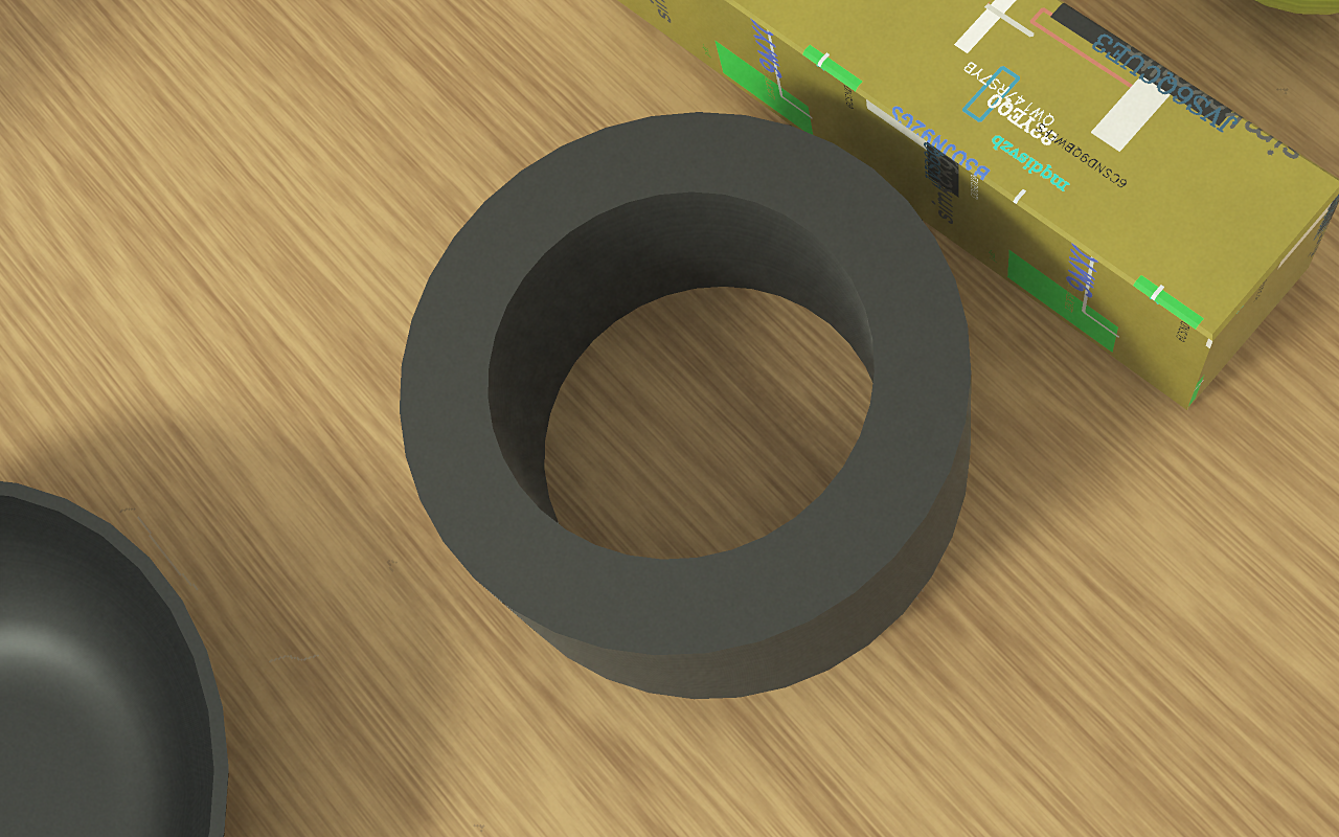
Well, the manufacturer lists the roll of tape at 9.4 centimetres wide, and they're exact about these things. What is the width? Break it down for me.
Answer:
True size = 9.4 cm (as stated)
There's nothing to calculate: the width is 9.4 cm.
